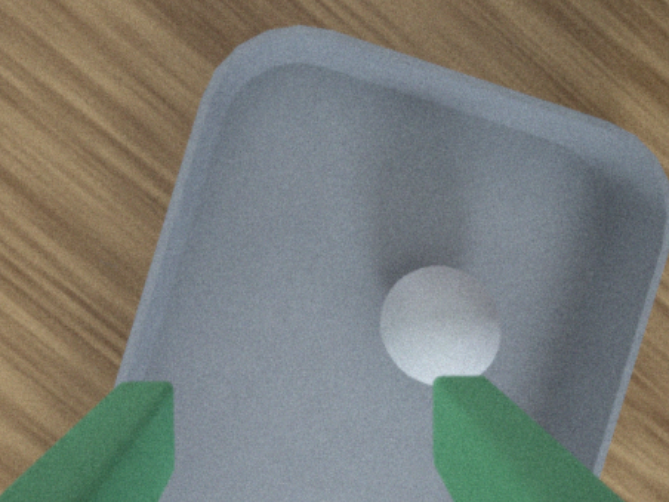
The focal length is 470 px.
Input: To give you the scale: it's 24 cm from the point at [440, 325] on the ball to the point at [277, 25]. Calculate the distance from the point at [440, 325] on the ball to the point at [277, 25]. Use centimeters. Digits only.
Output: 24
